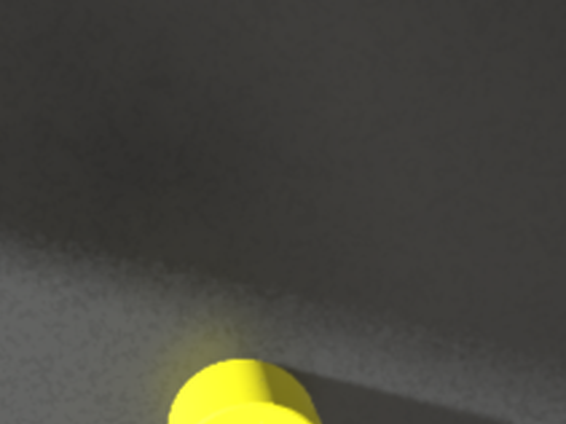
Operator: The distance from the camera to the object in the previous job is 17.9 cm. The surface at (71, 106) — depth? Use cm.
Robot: 19 cm
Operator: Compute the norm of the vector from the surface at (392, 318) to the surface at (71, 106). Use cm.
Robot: 8.5 cm
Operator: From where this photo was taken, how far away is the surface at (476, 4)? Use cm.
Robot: 19.7 cm
